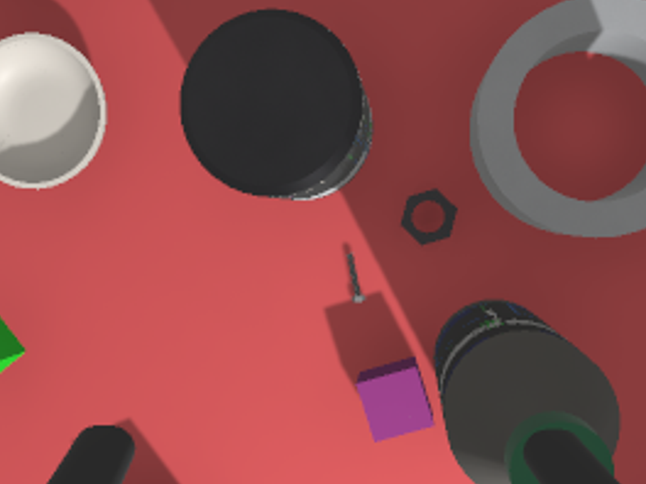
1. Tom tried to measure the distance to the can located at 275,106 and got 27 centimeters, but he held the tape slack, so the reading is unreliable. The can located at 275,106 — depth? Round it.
Roughly 32 centimeters from the viewpoint.
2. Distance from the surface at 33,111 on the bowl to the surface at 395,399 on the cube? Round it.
Just about 25 centimeters.
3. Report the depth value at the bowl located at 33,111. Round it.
Around 44 centimeters.
